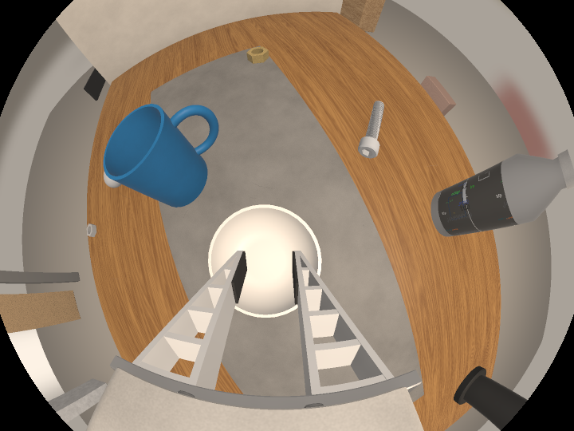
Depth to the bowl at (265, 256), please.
0.185 meters.
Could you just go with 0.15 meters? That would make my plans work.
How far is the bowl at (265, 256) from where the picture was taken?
0.185 meters.
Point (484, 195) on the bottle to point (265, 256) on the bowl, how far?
0.234 meters.
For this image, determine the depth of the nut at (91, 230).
0.18 meters.
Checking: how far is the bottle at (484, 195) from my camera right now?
0.11 meters.
